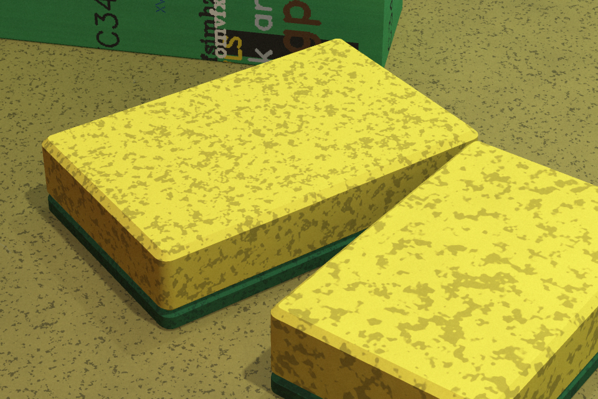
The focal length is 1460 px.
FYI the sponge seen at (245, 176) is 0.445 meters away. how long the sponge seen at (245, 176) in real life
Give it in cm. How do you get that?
Depth = 44.5 cm, as given
Opposite edges: (80, 242), (453, 115)
Size in pixels = √((453 - 80)² + (242 - 115)²) = 394 px
True size = depth · size in pixels / focal length = 44.5 · 394 / 1460 = 12.0 cm
